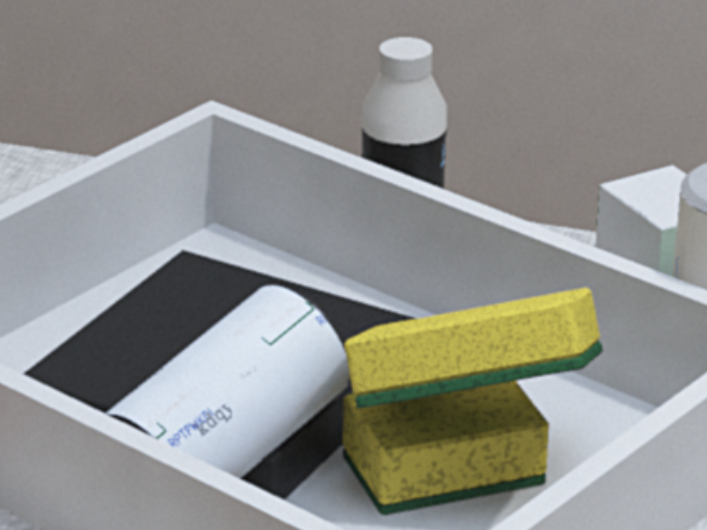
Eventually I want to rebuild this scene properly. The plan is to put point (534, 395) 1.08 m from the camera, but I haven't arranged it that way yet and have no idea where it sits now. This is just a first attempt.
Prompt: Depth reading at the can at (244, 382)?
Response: 1.31 m

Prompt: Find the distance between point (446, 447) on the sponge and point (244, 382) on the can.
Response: 0.11 m

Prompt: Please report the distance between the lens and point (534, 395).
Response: 1.44 m

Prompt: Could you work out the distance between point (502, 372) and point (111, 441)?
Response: 0.19 m

